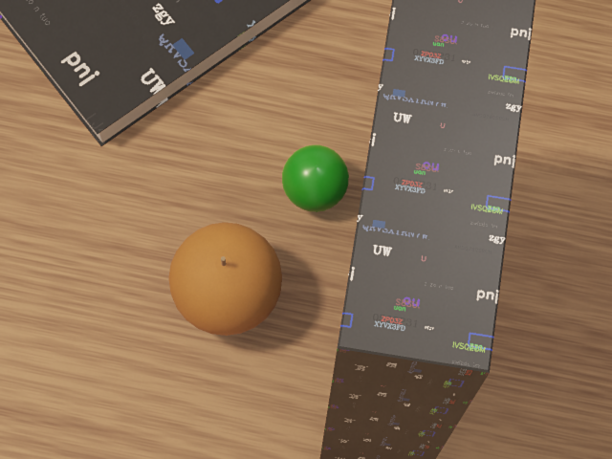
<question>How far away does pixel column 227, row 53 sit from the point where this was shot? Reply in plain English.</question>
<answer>I'd say 911 millimetres.</answer>
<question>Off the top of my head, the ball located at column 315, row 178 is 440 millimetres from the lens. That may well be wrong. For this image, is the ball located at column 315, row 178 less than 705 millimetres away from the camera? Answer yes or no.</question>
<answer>no</answer>
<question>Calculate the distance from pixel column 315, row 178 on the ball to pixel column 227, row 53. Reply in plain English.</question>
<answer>114 millimetres</answer>
